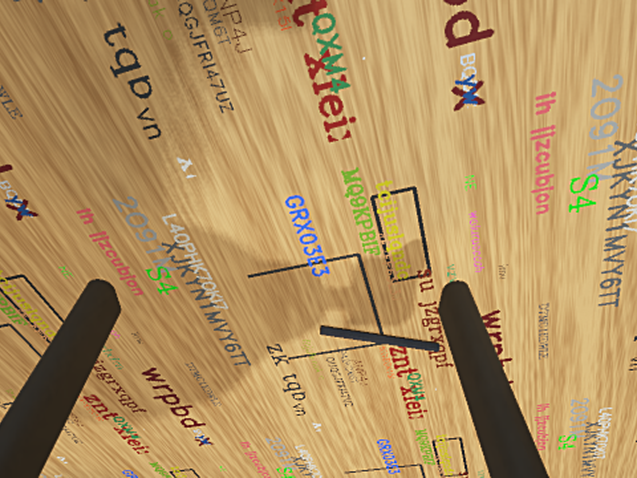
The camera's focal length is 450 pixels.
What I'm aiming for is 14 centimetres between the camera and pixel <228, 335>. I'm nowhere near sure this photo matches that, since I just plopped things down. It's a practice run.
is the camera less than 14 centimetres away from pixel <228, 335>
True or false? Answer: False.
